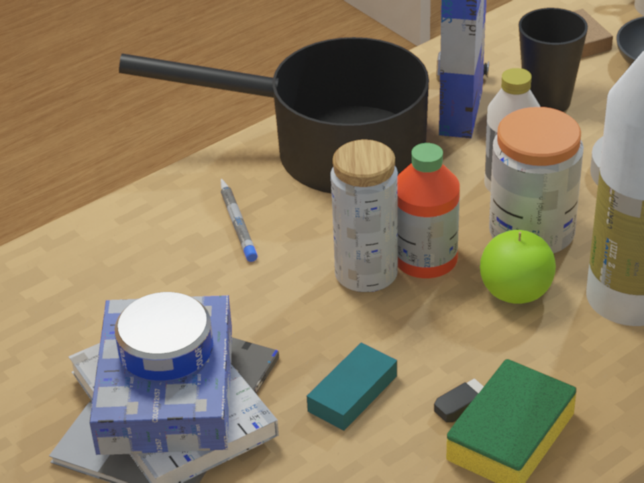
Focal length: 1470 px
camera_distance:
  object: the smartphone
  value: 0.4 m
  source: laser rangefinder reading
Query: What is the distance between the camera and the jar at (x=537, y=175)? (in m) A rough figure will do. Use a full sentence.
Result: The jar at (x=537, y=175) sits 1.4 m from the camera.
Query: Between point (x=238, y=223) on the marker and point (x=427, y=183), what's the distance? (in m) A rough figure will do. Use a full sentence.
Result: The 3D distance between point (x=238, y=223) on the marker and point (x=427, y=183) comes to 0.2 m.
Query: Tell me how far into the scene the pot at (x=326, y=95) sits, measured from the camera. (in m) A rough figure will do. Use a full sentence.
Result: The depth of the pot at (x=326, y=95) is 1.7 m.
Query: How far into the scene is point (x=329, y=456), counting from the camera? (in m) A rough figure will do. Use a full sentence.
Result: The depth of point (x=329, y=456) is 1.3 m.
